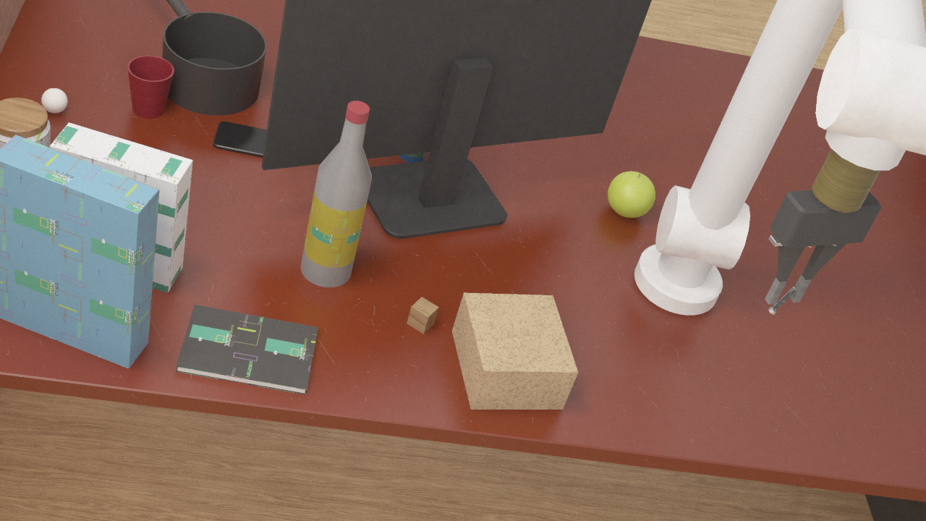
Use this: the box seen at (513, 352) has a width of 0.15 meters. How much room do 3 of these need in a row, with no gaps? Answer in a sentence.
It works out to 0.45 meters.
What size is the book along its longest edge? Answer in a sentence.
The true length of the book, not its pixel size, is 0.16 meters.
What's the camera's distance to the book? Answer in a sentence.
The book sits 1.53 meters from the camera.
